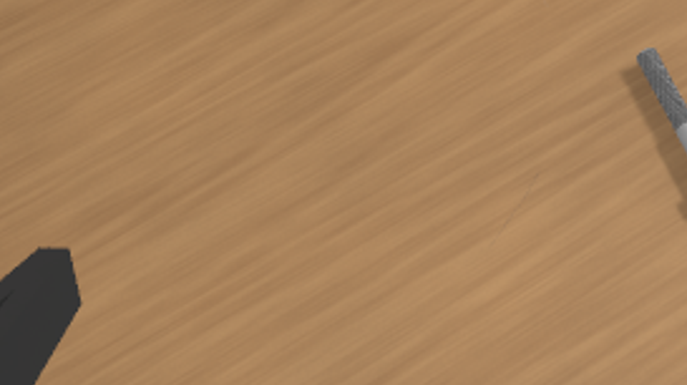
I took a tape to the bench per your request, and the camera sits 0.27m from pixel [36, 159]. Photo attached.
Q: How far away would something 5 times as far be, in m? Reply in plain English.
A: It works out to 1.35m.
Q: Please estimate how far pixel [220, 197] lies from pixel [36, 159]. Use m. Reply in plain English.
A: I get 0.046m.
